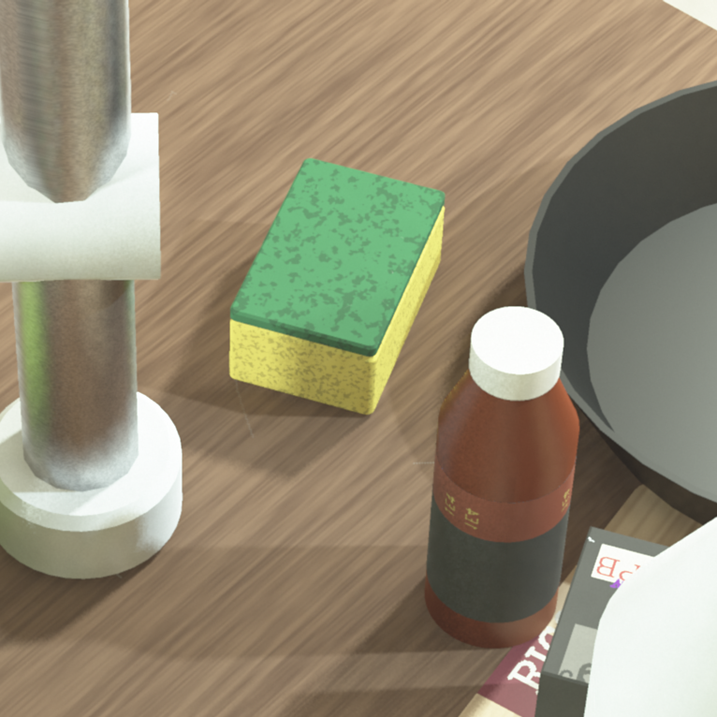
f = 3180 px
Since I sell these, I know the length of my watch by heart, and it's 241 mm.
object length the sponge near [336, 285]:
96 mm
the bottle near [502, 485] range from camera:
1062 mm
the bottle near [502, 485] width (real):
47 mm
